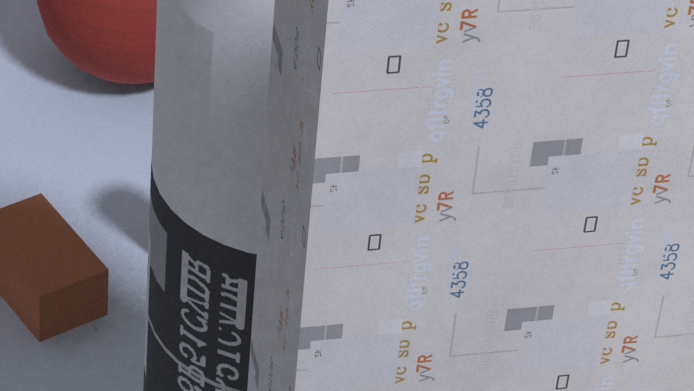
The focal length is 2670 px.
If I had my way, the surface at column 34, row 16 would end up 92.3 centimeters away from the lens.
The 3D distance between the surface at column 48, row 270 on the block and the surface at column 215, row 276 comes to 18.3 centimeters.
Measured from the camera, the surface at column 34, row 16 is 114.6 centimeters away.
